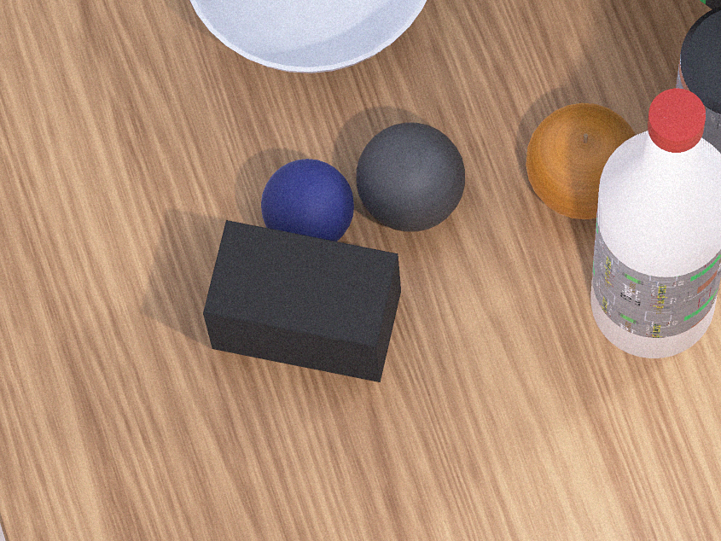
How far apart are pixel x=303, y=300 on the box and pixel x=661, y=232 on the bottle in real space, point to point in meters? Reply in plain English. Around 0.24 m, point to point.
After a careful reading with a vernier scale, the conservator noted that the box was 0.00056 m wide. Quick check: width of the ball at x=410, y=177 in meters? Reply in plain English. Roughly 0.07 m.
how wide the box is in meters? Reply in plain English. It looks closer to 0.12 m, so I'd double-check that 0.00056 m.
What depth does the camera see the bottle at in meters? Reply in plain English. The depth is 1.85 m.
